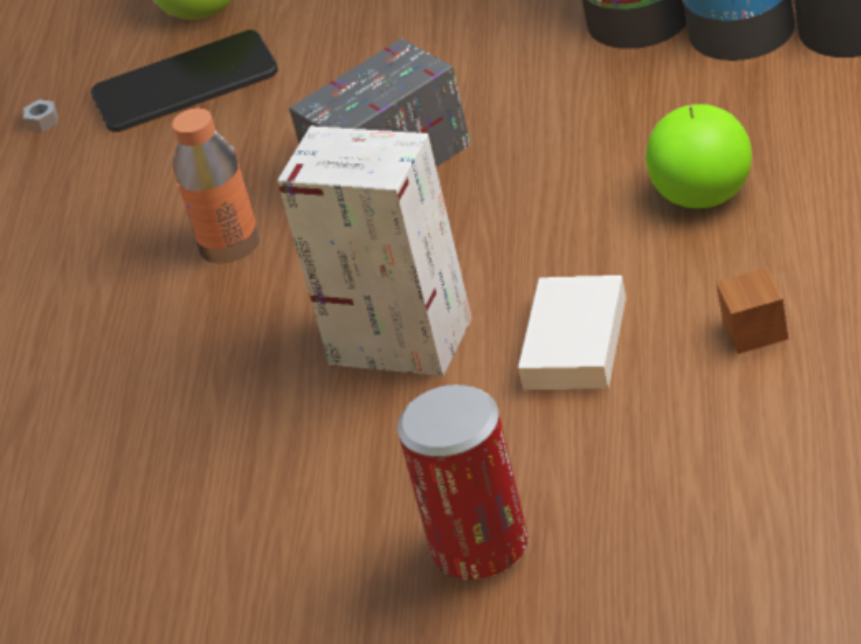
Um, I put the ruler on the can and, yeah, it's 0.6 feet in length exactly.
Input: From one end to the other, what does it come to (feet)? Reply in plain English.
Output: The true length of the can, not its pixel size, is 0.6 feet.
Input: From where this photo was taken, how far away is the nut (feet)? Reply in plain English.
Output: The range from the camera to the nut is 10.5 feet.
